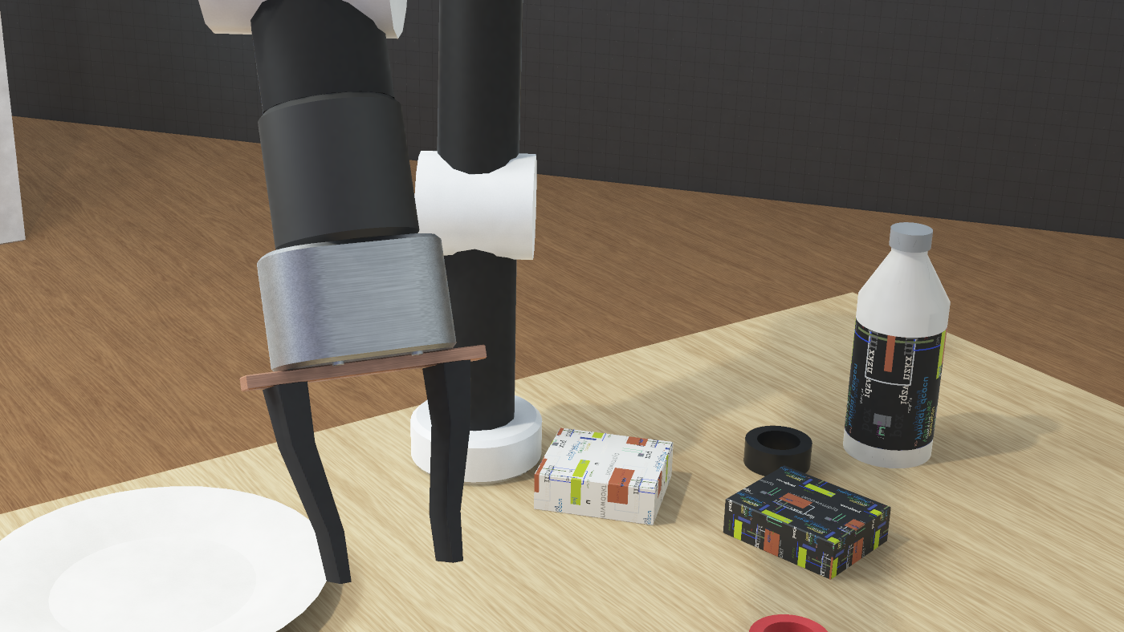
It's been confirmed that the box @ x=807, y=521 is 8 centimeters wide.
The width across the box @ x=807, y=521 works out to 8 centimeters.
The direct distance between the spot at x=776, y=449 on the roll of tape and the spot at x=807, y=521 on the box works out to 10 centimeters.
